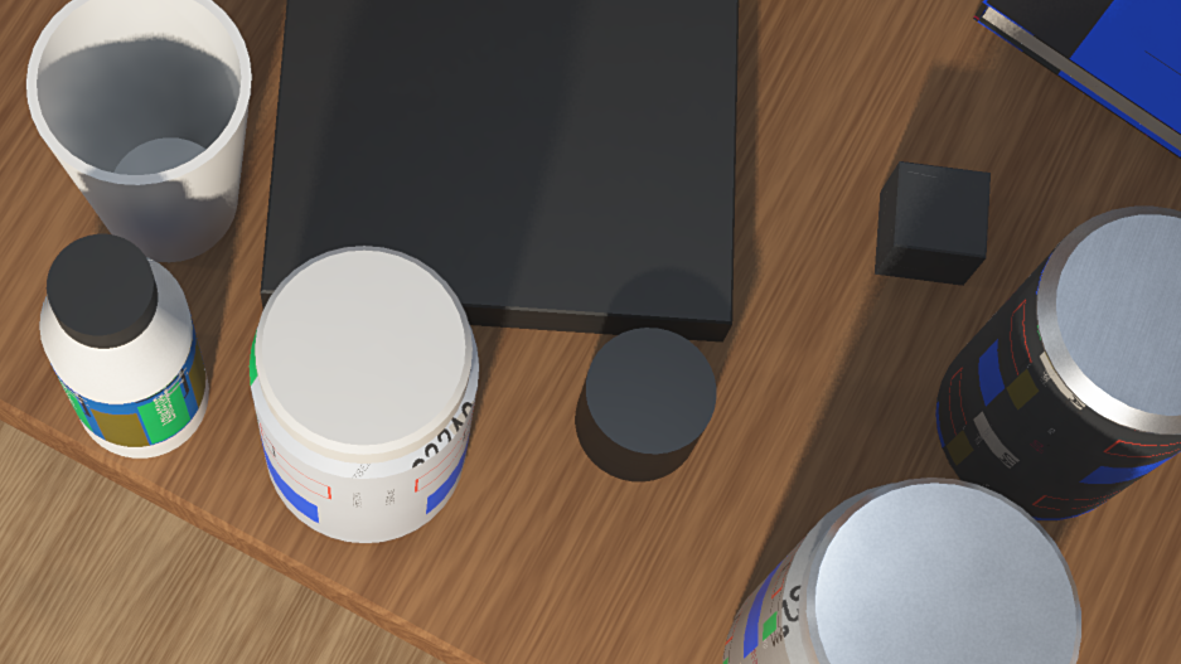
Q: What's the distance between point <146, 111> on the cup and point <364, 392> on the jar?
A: 17 cm
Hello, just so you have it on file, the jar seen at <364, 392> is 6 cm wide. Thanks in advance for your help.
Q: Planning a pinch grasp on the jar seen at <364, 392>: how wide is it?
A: 6 cm
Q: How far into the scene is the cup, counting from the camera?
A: 68 cm
